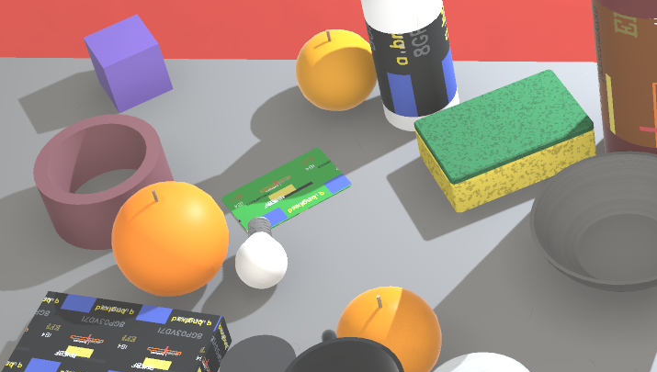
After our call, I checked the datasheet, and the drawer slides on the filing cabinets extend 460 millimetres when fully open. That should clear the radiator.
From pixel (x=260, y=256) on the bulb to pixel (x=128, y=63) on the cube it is 251 millimetres.
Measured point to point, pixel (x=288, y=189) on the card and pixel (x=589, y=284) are 265 millimetres apart.
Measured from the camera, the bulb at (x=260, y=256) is 1150 millimetres away.
